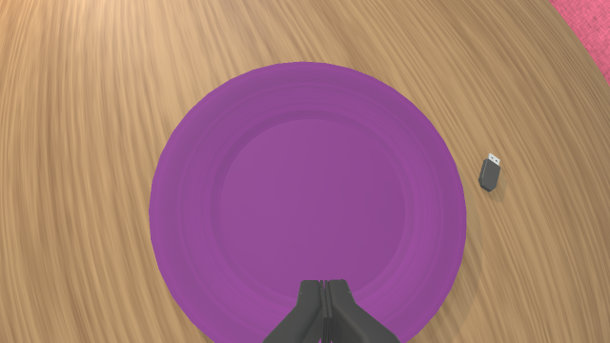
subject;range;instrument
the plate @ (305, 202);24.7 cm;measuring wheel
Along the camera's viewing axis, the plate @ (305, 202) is 24.7 cm out.
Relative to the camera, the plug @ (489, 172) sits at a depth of 27.3 cm.
